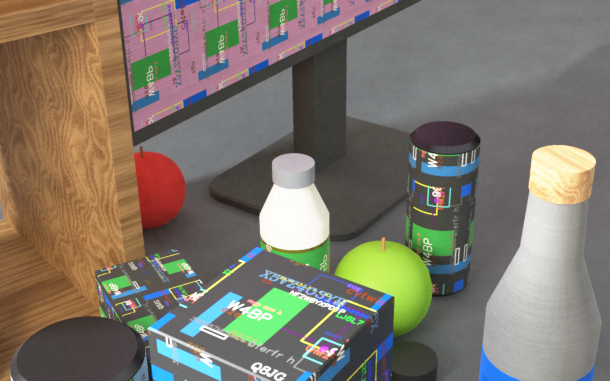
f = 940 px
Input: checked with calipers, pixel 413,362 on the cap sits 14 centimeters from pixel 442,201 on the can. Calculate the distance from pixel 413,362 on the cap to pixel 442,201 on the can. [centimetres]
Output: 14
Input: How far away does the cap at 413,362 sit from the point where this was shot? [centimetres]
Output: 72.9
